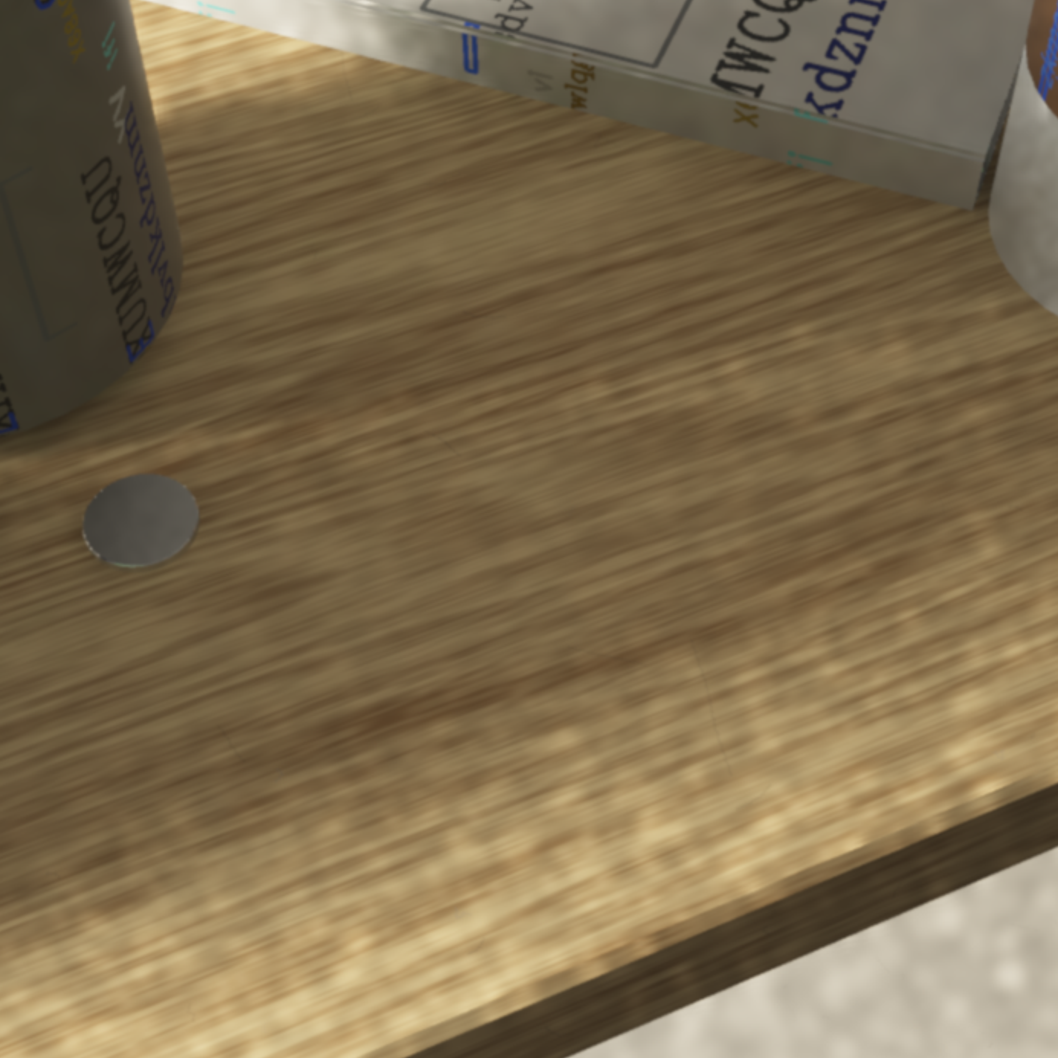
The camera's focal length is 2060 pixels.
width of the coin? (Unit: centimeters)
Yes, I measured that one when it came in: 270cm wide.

I think there's been a mix-up: it looks like 1.9cm, not 270cm.

